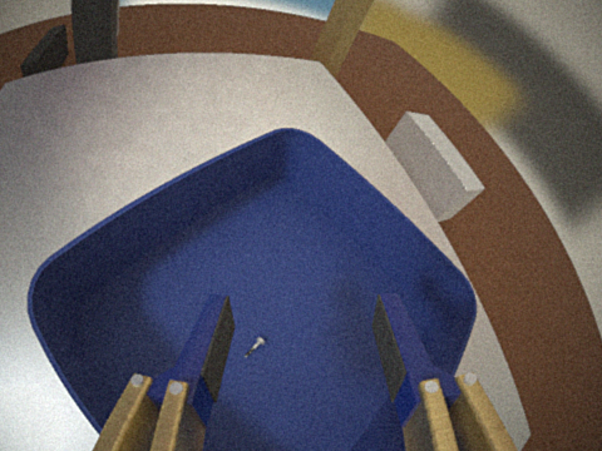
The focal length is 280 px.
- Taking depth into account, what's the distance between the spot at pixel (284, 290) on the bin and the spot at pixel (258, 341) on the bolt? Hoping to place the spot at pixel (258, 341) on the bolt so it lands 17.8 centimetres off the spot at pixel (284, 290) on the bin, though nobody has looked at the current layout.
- Approximately 5.7 centimetres
